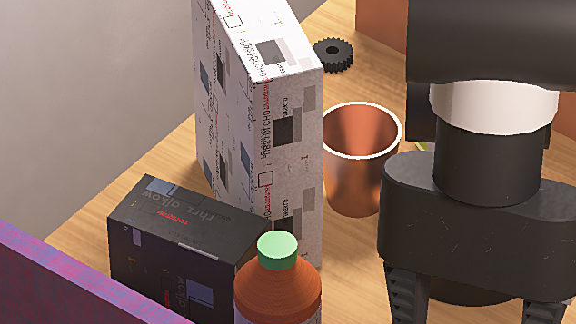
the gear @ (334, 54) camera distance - 221 cm
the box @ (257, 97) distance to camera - 188 cm
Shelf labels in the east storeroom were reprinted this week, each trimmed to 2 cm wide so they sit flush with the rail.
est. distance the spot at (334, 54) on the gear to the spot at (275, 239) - 39 cm
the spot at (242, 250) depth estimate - 192 cm
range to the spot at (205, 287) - 194 cm
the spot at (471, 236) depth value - 154 cm
